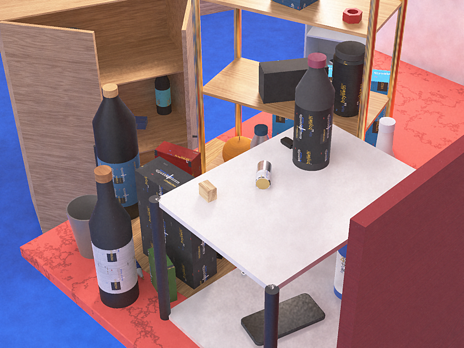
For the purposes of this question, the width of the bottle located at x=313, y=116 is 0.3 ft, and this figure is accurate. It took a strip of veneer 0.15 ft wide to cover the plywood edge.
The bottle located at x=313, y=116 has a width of 0.3 ft.
